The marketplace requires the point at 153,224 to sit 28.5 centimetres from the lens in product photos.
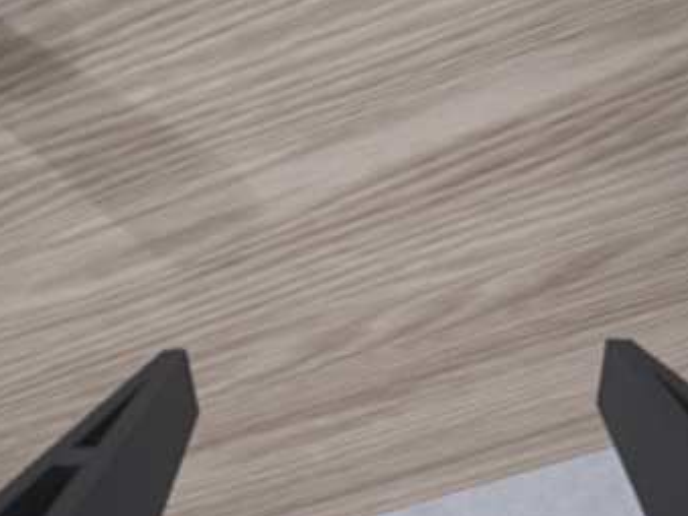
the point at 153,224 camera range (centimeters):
38.8
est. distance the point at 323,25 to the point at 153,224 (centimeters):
17.1
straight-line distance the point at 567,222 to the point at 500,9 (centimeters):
14.8
